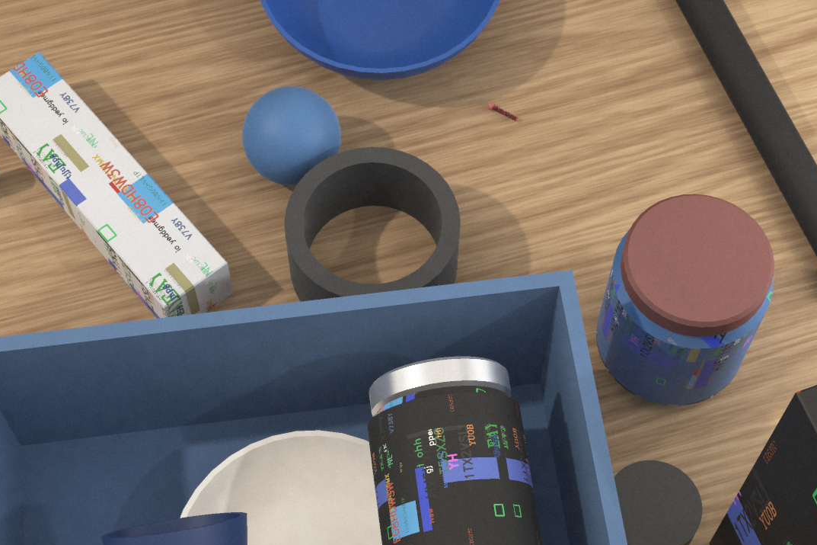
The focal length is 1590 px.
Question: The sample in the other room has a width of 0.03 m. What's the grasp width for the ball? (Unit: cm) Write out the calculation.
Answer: Depth ~ 89.7 cm
Opposite edges: (250, 163), (327, 102)
Span in pixels = sqrt((327 - 250)**2 + (163 - 102)**2) = 98 px
Real span = depth * span in pixels / focal length = 89.7 * 98 / 1590 = 5.5 cm
